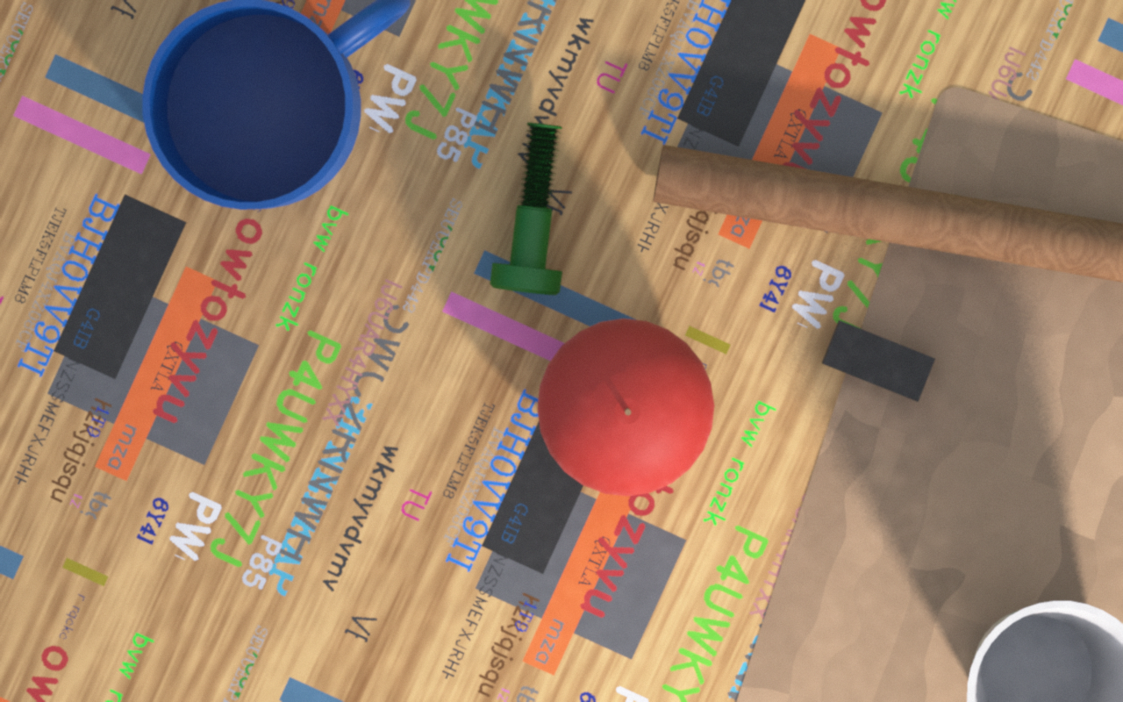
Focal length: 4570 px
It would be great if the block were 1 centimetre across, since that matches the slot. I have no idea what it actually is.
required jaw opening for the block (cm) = 2
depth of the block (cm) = 197
